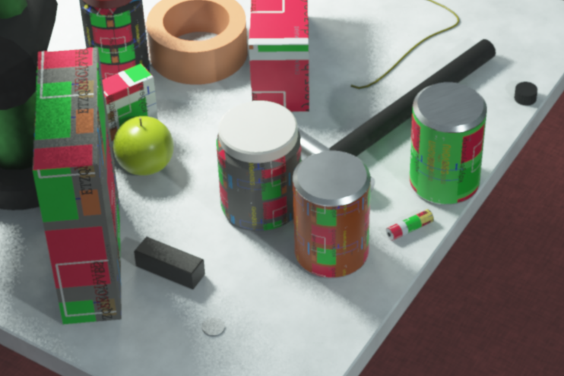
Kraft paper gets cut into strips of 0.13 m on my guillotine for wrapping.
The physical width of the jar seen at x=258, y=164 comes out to 0.08 m.
